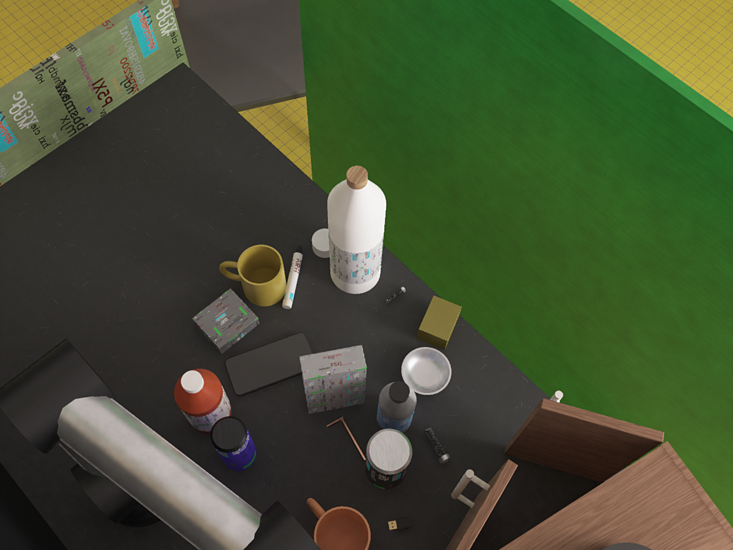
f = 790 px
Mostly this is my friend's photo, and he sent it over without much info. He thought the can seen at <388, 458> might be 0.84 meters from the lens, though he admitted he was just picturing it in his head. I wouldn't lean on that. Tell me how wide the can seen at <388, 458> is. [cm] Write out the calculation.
Distance ≈ 112.2 cm
Opposite edges: (365, 453), (409, 464)
Apparent size = √((409 − 365)² + (464 − 453)²) = 45 px
Real size = distance × apparent size / focal length = 112.2 × 45 / 790 = 6.4 cm
